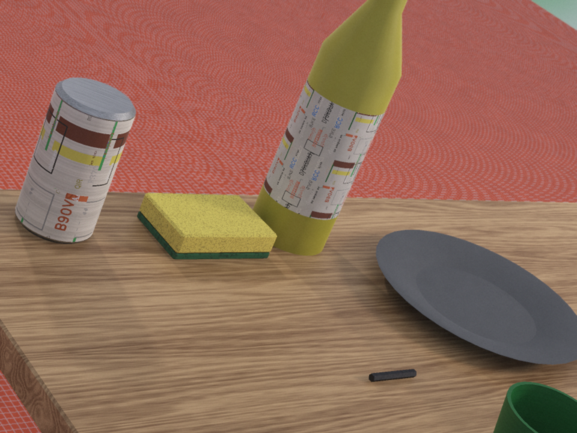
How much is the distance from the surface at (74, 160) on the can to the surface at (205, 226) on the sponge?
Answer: 15.2 centimeters
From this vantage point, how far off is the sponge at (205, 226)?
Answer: 110.1 centimeters
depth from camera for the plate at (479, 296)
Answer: 124.3 centimeters
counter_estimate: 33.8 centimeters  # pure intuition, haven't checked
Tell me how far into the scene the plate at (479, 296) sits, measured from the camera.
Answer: 124.3 centimeters
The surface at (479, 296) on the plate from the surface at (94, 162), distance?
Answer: 43.3 centimeters
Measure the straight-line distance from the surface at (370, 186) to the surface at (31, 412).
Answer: 271.7 centimeters
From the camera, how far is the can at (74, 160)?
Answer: 99.5 centimeters
